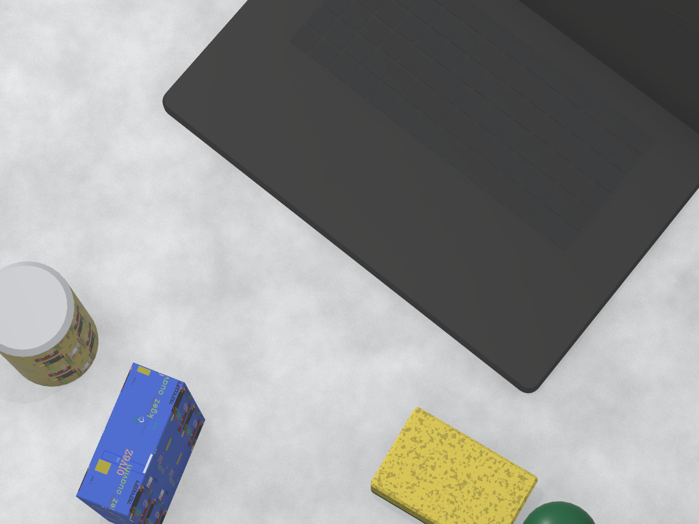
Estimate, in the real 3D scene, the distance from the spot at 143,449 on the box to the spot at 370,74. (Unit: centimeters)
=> 36.8
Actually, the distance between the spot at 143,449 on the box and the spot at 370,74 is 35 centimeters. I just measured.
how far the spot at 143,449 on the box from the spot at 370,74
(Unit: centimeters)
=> 35
